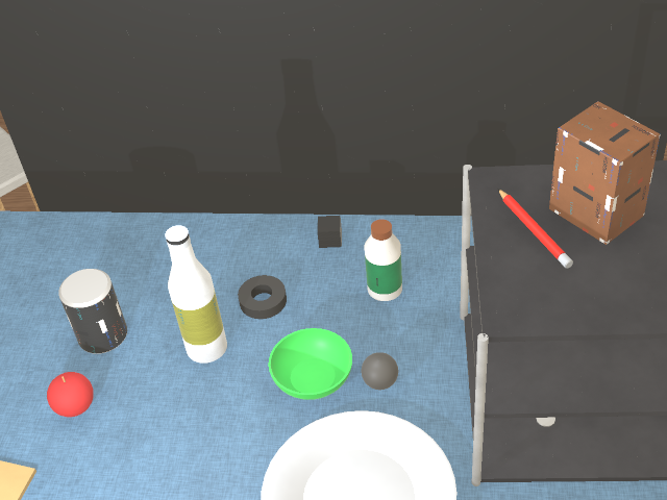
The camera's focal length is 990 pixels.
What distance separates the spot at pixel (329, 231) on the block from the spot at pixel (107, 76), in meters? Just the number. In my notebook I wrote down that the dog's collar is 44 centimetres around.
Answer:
0.473
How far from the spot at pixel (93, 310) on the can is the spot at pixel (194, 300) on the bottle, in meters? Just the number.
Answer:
0.158
